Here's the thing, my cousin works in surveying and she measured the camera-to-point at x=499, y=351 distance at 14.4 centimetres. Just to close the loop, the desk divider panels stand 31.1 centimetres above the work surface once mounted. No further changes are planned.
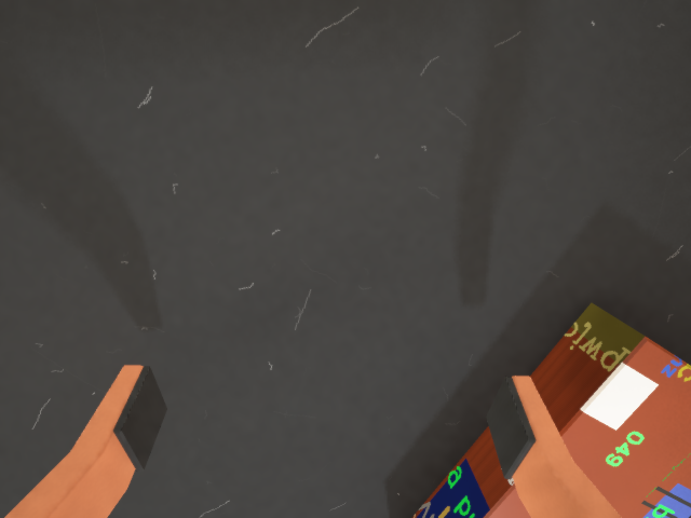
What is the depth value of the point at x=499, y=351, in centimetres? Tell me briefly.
Depth: 14.4 centimetres.
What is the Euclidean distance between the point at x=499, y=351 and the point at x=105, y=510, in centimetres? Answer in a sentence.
It comes to 12.6 centimetres.
